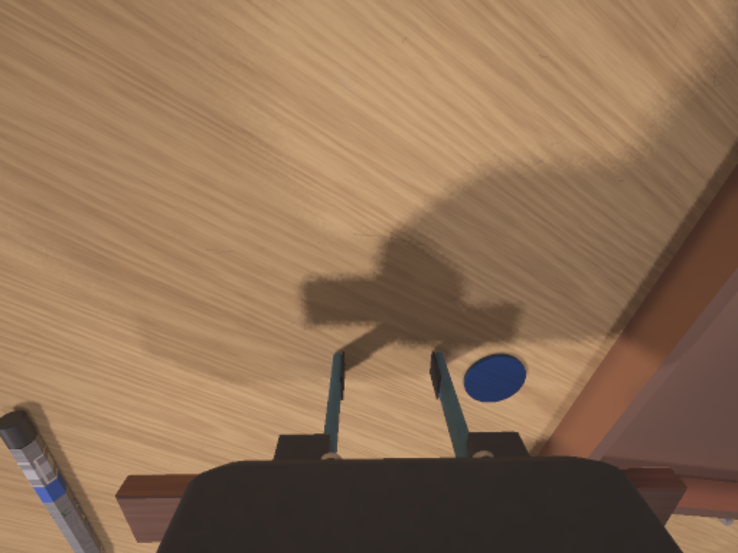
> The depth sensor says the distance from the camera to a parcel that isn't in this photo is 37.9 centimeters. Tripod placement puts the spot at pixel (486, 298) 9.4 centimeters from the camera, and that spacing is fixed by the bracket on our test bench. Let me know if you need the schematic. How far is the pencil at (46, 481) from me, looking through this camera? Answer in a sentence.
The camera is 11.2 centimeters from the pencil at (46, 481).
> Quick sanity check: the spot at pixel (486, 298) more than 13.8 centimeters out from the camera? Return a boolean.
False
